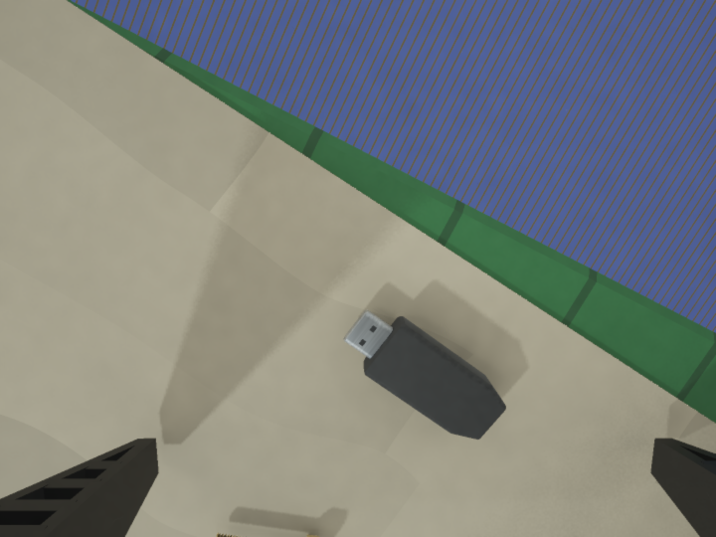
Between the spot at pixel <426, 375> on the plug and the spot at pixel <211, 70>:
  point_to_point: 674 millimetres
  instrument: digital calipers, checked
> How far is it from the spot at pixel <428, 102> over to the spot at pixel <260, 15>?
250 millimetres.
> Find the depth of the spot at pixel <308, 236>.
80 millimetres.
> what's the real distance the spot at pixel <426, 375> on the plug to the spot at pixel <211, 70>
674 millimetres.
